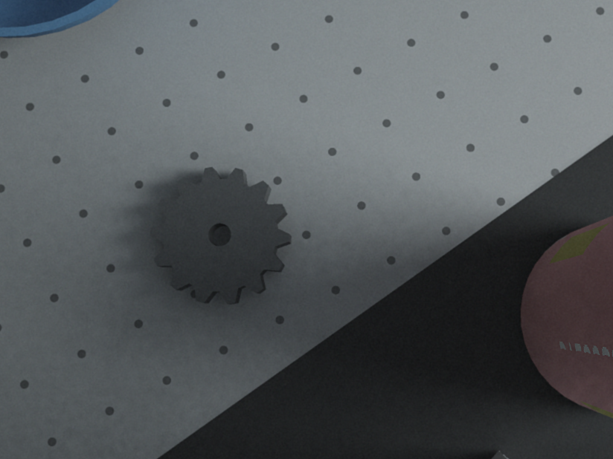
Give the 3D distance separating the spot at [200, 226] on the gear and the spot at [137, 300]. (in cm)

3.6 cm

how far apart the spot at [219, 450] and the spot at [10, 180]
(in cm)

12.4 cm

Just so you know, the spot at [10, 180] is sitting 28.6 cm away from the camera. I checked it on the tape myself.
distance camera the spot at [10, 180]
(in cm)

28.6 cm

